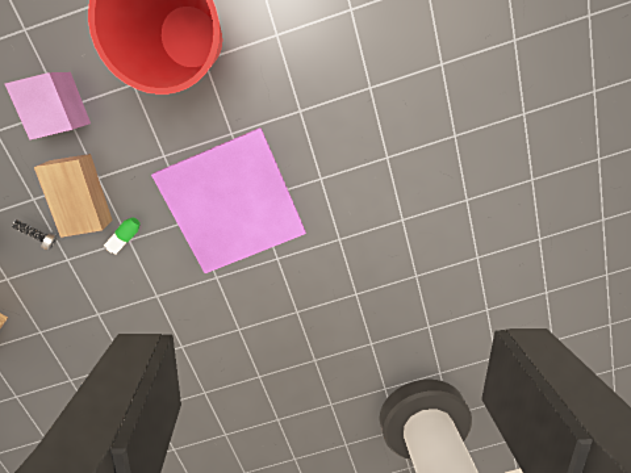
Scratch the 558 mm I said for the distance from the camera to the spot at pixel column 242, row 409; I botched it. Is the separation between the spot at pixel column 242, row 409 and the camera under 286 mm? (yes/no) No
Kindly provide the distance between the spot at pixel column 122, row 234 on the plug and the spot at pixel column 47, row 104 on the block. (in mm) ~109 mm
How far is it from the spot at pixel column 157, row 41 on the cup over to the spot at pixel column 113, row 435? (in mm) ~304 mm
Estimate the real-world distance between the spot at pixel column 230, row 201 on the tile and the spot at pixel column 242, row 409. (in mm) ~219 mm
